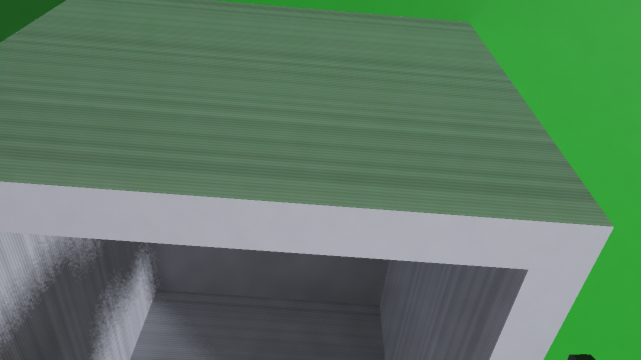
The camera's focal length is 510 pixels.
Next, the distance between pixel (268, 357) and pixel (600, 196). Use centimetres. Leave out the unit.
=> 11.5
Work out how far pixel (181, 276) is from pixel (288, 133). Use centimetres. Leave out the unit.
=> 11.8
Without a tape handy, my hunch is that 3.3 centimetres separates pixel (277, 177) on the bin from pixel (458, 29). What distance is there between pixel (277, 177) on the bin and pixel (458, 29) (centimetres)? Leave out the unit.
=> 7.7
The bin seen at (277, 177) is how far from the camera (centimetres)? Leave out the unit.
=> 6.4
